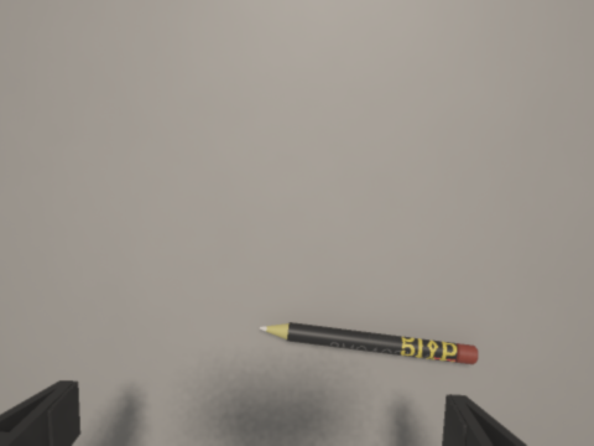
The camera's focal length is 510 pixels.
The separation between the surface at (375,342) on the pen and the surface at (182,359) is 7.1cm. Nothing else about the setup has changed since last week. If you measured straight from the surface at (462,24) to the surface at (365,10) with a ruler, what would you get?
3.1cm
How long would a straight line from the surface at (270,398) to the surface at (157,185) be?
8.8cm
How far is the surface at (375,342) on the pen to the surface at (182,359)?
7.1cm
